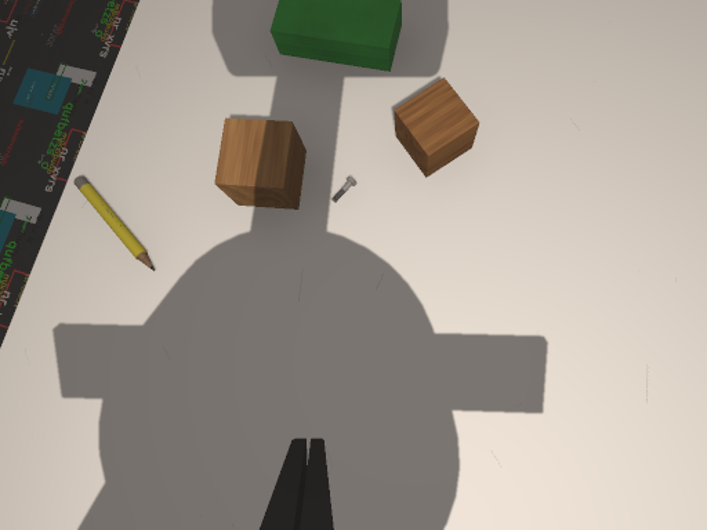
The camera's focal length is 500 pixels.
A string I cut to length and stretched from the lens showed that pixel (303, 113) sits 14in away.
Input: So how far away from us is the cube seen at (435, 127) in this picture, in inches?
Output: 11.9
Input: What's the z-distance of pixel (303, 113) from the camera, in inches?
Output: 14
